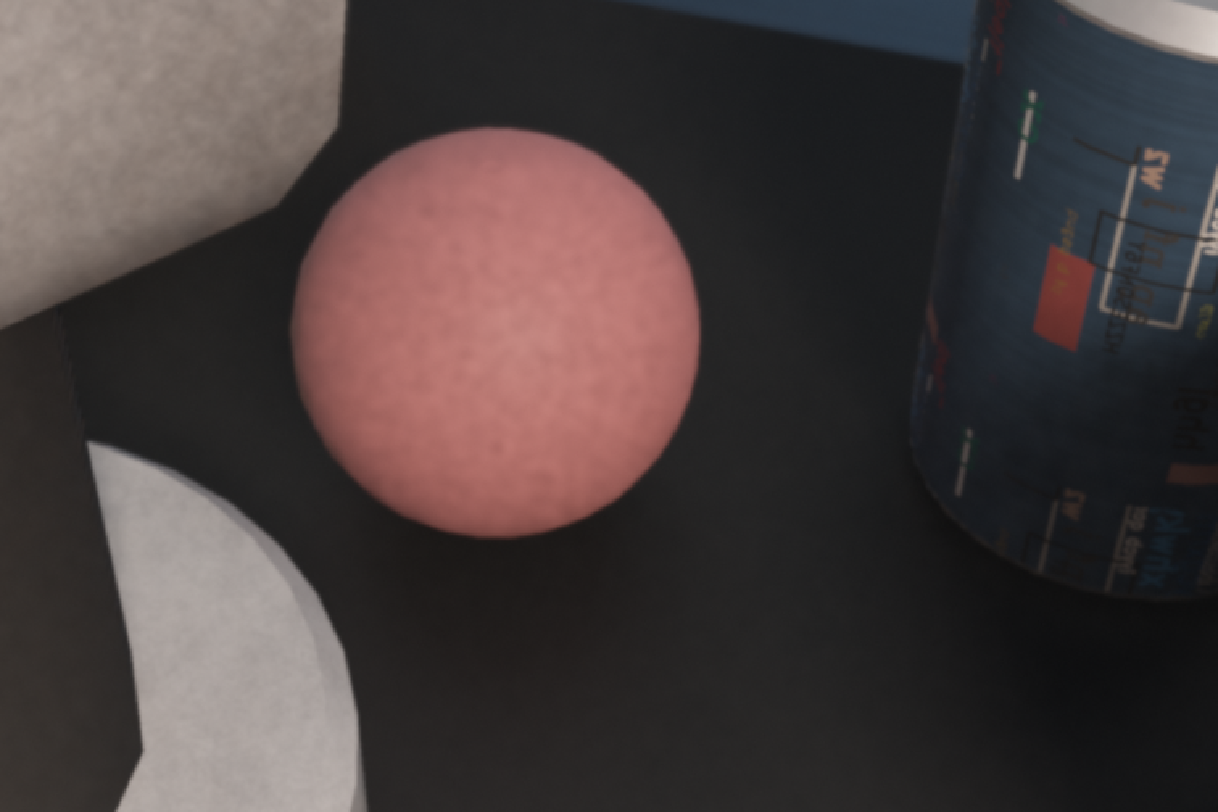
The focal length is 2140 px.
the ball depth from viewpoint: 0.317 metres
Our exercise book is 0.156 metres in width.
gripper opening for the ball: 0.064 metres
